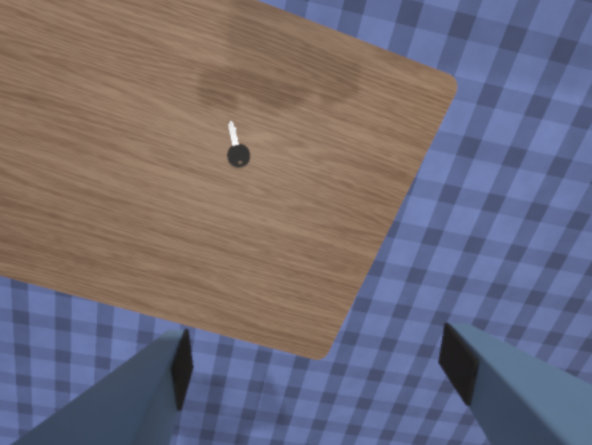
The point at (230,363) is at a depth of 0.41 meters.
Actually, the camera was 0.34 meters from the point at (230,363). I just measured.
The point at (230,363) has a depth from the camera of 0.34 meters.
